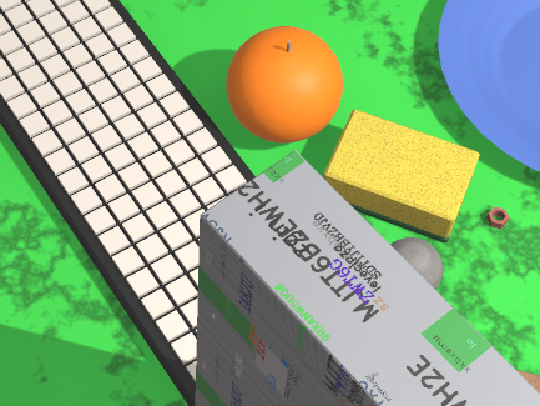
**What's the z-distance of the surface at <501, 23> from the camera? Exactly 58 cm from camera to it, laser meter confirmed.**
58 cm

